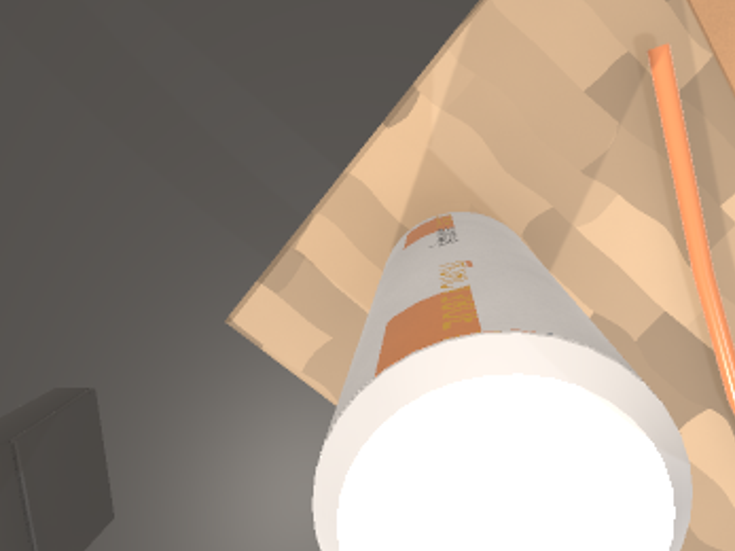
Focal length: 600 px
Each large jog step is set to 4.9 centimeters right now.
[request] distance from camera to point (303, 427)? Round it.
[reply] 91 centimeters
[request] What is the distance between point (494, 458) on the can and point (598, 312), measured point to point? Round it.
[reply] 14 centimeters
